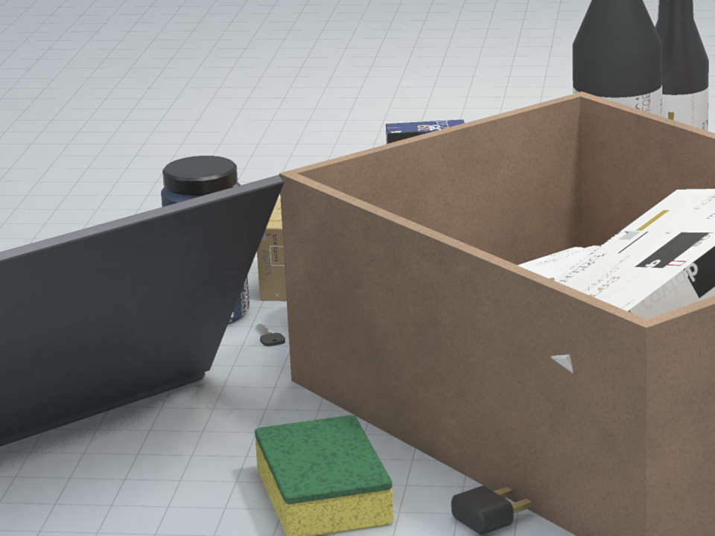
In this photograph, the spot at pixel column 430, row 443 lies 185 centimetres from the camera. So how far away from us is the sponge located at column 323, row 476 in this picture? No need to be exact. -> Approx. 174 centimetres
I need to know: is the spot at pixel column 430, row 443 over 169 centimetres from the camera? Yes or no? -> Yes
